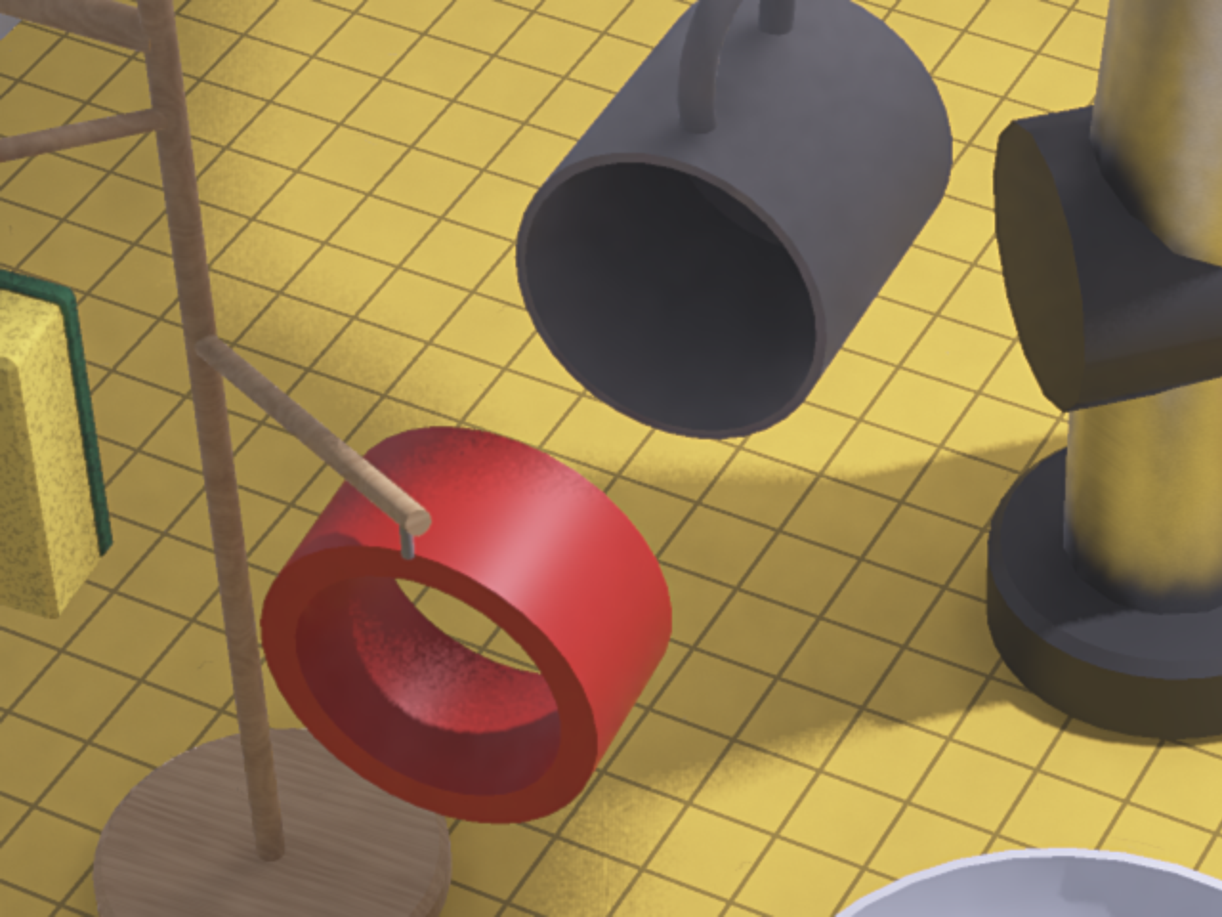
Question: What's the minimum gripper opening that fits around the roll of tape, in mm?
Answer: 94 millimeters

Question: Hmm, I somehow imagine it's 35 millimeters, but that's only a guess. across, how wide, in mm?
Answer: 94 millimeters

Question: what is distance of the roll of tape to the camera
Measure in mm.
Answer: 1177 millimeters

